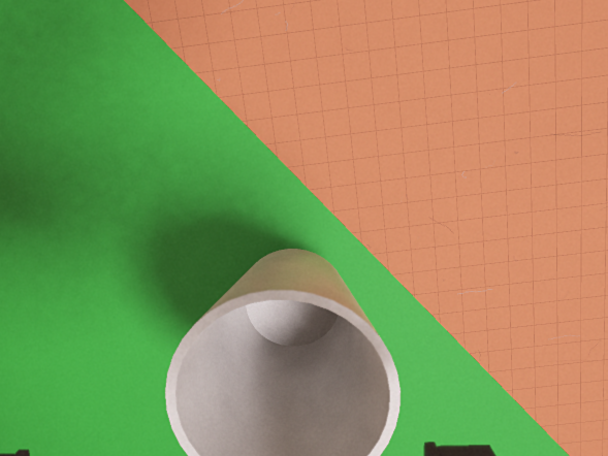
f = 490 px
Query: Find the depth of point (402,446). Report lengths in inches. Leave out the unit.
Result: 9.7
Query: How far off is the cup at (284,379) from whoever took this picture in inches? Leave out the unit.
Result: 8.2
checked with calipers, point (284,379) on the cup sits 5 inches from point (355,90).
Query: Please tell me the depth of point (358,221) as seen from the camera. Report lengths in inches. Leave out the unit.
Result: 8.8
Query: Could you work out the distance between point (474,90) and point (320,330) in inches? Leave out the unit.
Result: 5
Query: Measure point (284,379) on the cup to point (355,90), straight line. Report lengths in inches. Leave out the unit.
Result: 5
